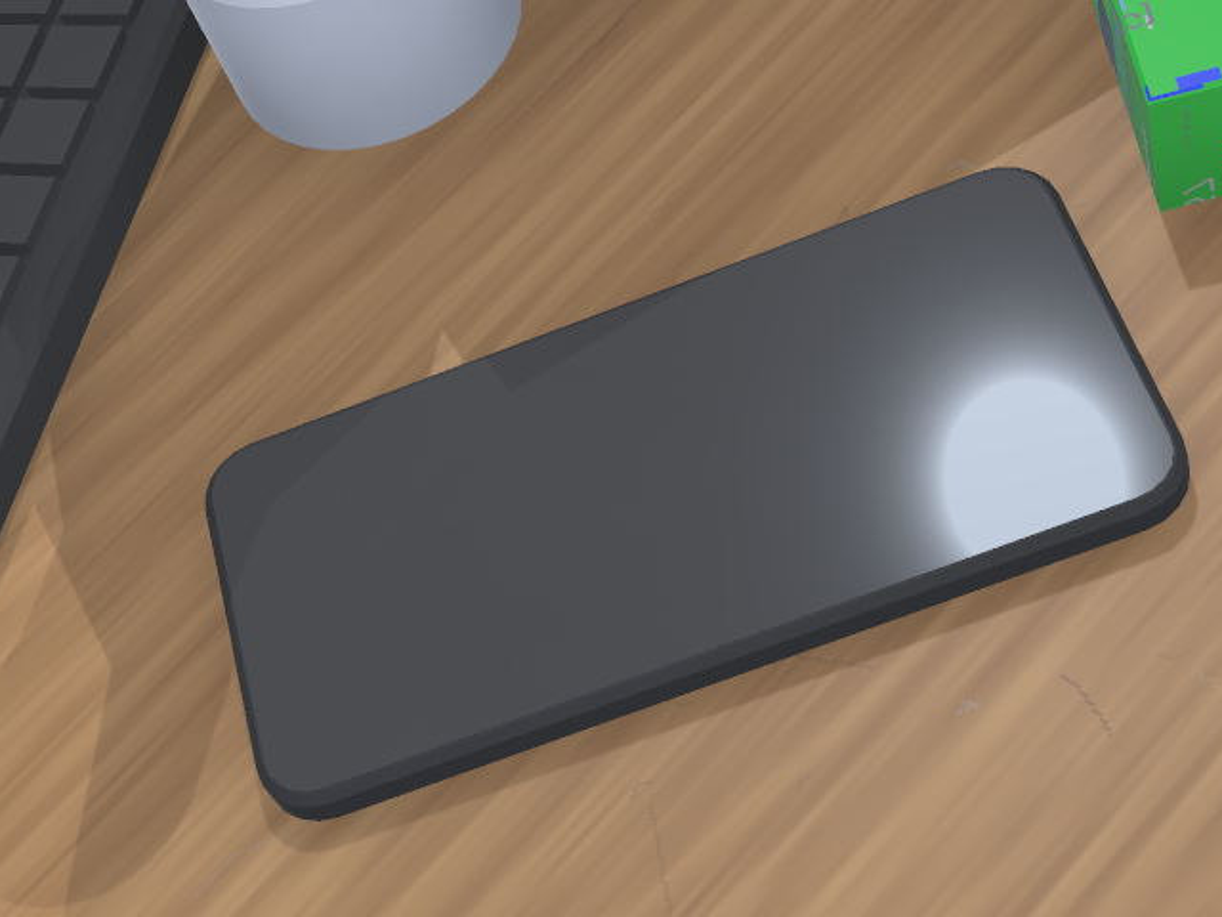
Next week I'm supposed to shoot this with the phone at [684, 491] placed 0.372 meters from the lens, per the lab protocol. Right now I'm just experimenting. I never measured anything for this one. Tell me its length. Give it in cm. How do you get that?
Distance from the camera ≈ 41.4 cm
Edge pixels: (233, 647), (1125, 328)
Span in the image = sqrt((1125 - 233)^2 + (647 - 328)^2) = 947 px
Focal length ≈ 2550 px
True span = distance from the camera * span in the image / focal length = 41.4 * 947 / 2550 = 15.4 cm
